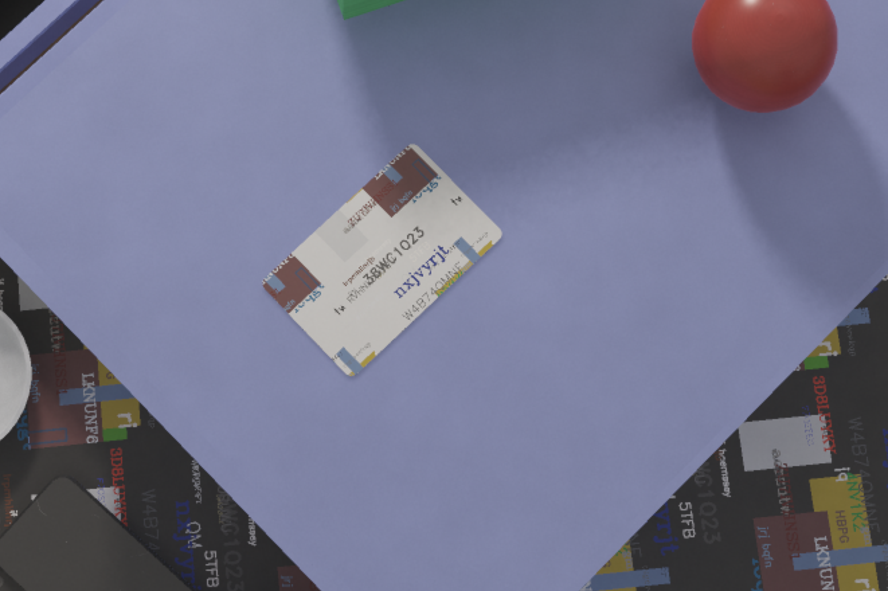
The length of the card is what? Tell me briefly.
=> around 0.086 meters
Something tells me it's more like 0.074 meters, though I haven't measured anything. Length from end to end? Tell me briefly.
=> Roughly 0.086 meters at its longest.
